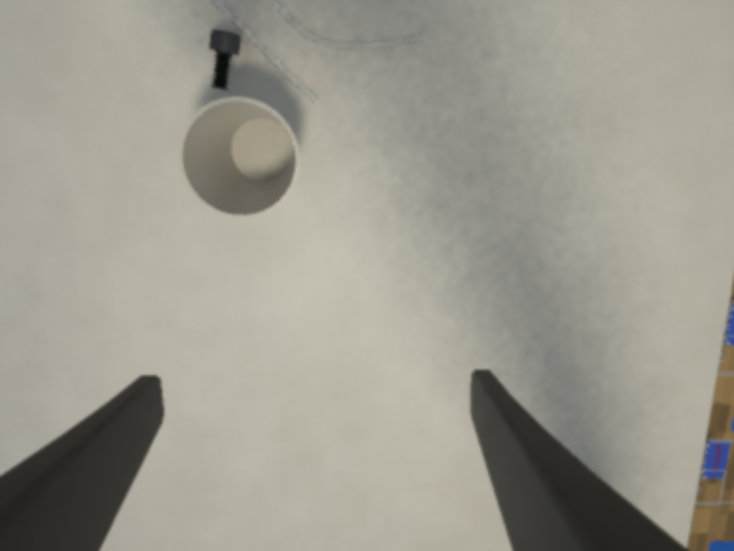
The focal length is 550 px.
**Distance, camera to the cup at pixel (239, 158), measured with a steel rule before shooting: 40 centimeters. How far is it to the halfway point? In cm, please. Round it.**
20 centimeters

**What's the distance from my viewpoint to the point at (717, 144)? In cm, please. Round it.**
around 41 centimeters

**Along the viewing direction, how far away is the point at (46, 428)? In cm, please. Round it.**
around 47 centimeters

